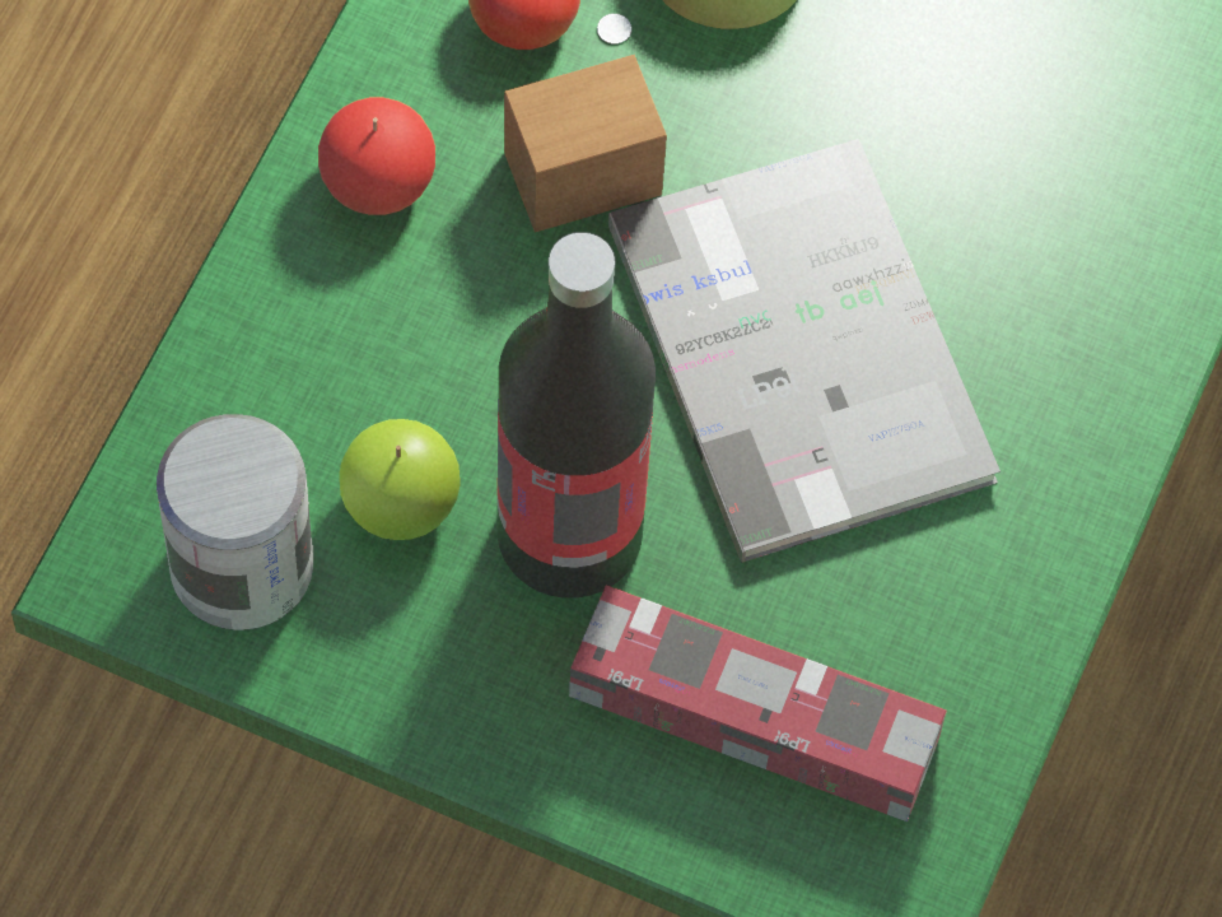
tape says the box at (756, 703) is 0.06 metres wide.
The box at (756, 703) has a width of 0.06 metres.
